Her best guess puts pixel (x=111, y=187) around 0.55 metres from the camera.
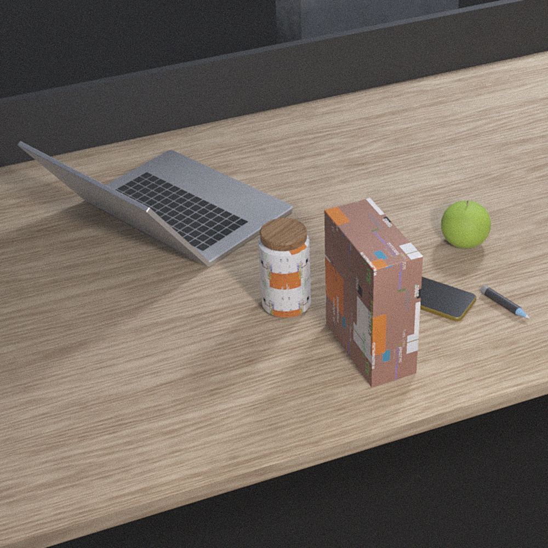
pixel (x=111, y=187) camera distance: 1.93 metres
